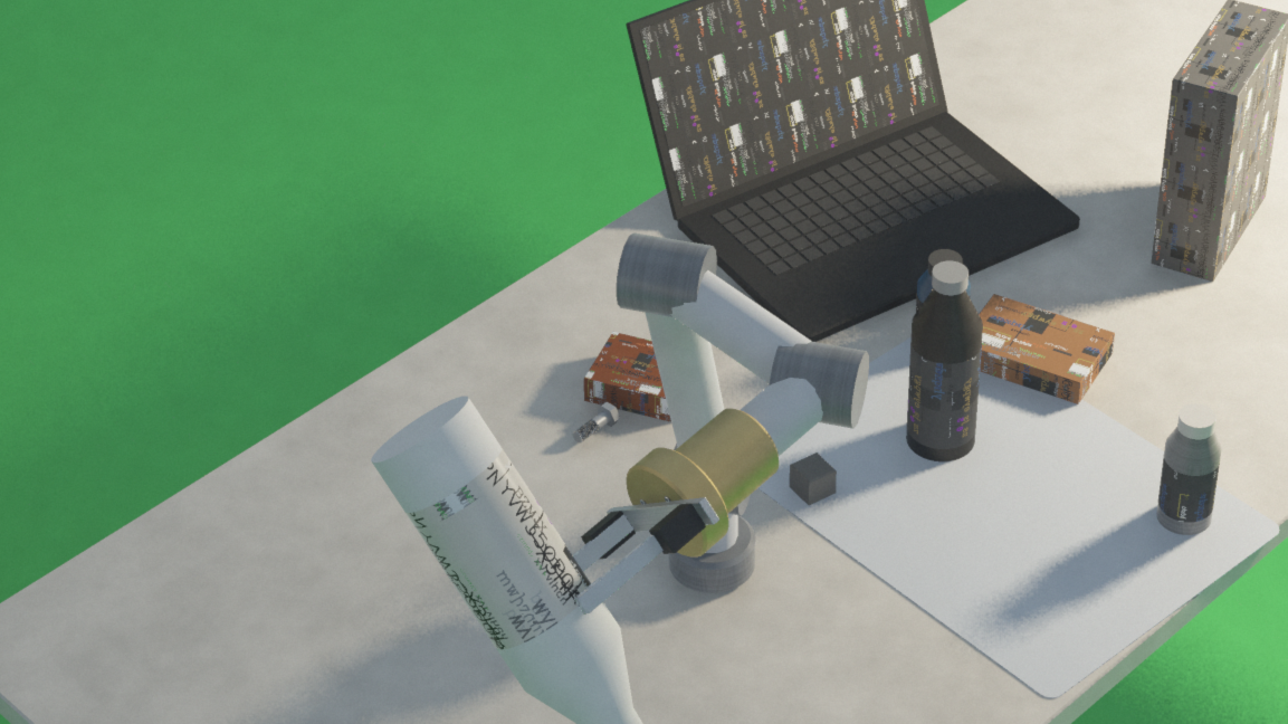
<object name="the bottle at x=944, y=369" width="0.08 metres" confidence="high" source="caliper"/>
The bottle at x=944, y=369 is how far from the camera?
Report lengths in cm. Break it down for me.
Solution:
Actual size = 8.0 cm, as given
Opposite edges: (910, 359), (980, 363)
Size in pixels = √((980 - 910)² + (363 - 359)²) = 70 px
Focal length ≈ 2820 px
Distance from the camera = focal length · actual size / size in pixels = 2820 · 8.0 / 70 = 322.3 cm
